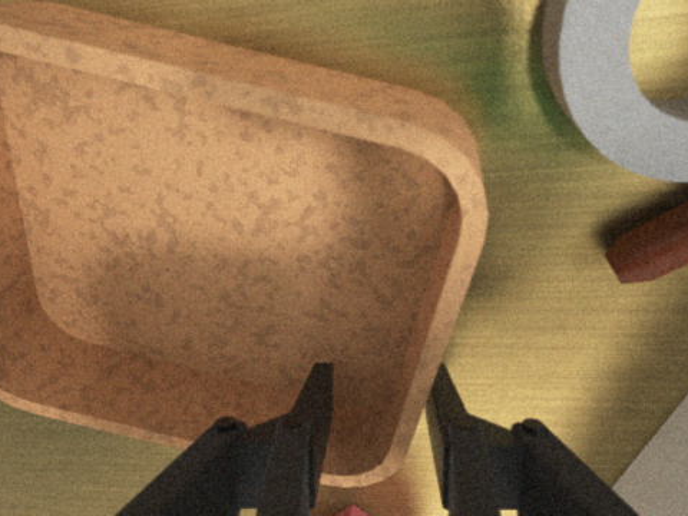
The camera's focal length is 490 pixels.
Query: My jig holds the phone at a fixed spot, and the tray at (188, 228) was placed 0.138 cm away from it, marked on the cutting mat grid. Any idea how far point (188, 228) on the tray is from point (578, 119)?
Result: Roughly 0.101 m.
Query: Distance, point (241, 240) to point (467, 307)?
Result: Roughly 0.066 m.
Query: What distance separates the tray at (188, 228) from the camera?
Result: Roughly 0.138 m. The 0.138 cm figure must have the wrong number or unit.
